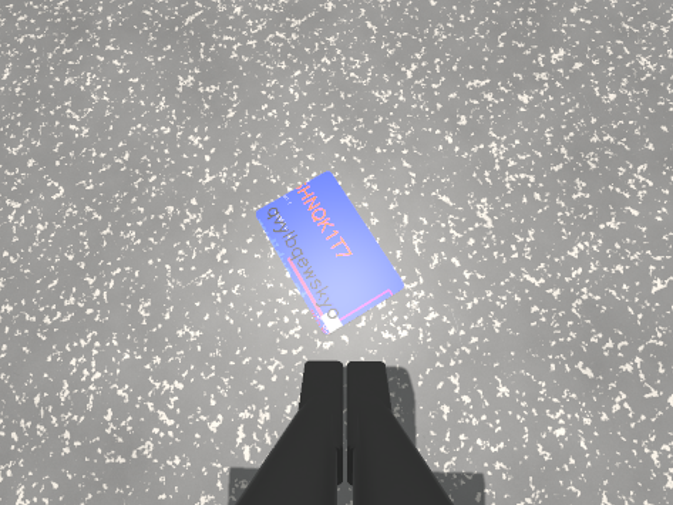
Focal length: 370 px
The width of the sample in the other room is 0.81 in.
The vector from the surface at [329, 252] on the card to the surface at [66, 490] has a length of 7 in.
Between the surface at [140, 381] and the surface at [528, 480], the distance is 8 in.
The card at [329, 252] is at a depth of 9 in.
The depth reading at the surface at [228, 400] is 8 in.
